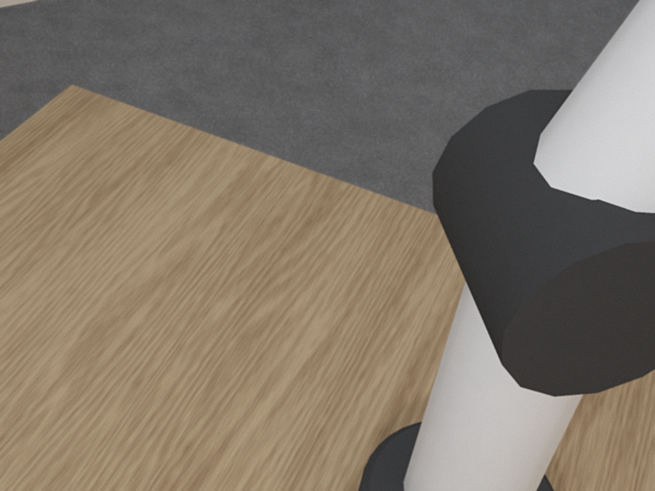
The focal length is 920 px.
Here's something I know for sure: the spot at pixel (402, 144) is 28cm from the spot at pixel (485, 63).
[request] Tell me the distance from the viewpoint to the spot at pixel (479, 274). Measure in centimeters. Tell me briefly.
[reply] 20.9 cm from the camera.
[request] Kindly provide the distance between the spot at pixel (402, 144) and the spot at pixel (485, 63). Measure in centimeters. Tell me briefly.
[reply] 28 cm
